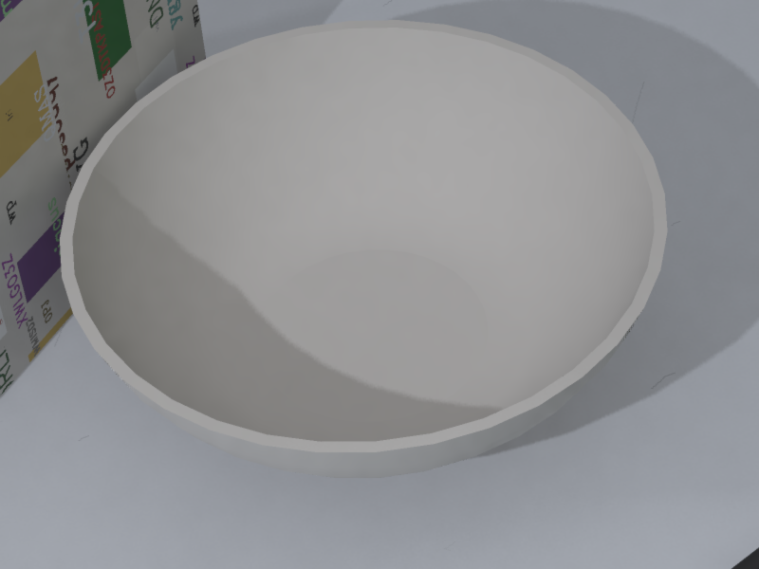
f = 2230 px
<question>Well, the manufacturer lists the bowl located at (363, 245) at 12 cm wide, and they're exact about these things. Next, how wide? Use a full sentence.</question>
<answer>The width of the bowl located at (363, 245) is 12 cm.</answer>
